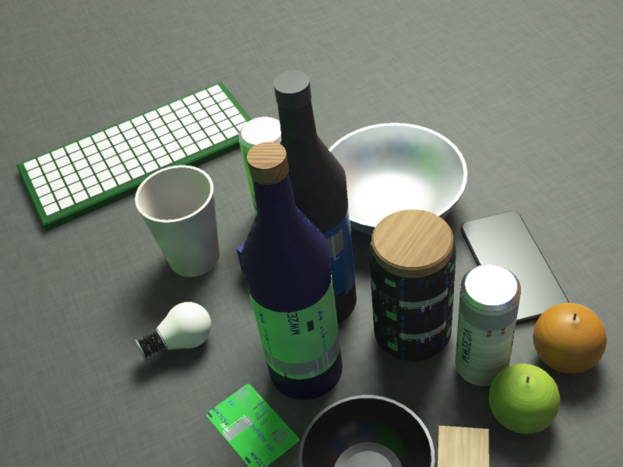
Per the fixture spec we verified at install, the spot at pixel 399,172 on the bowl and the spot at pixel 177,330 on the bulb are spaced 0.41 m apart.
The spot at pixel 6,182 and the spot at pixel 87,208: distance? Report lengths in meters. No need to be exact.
0.17
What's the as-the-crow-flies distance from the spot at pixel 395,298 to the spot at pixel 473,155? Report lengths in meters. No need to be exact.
0.4
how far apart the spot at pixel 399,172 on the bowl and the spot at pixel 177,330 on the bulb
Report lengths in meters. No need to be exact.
0.41
